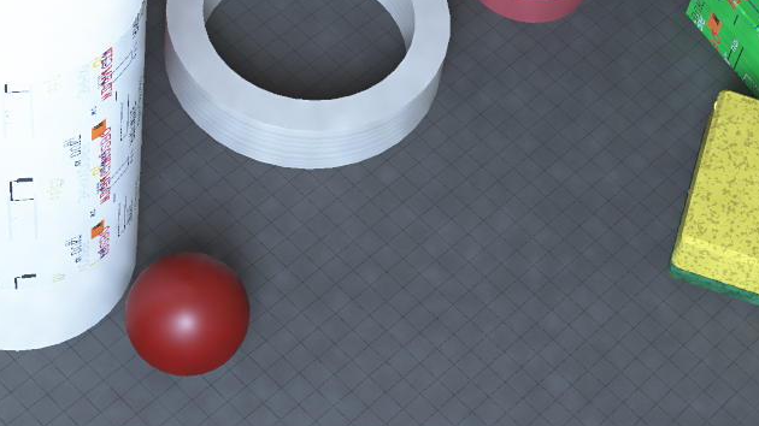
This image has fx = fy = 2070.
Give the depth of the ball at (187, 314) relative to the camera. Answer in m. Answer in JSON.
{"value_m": 0.645}
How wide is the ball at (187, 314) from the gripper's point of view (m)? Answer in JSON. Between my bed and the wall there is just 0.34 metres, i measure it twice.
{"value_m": 0.038}
